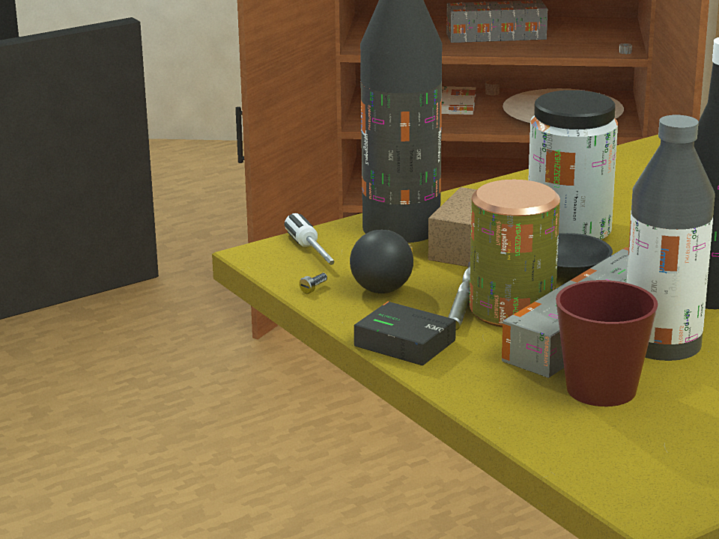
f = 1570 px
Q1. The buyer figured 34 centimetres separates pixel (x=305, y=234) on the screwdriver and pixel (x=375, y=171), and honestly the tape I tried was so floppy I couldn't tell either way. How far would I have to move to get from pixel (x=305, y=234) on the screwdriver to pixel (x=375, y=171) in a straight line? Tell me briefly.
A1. About 8.9 centimetres, straight-line.

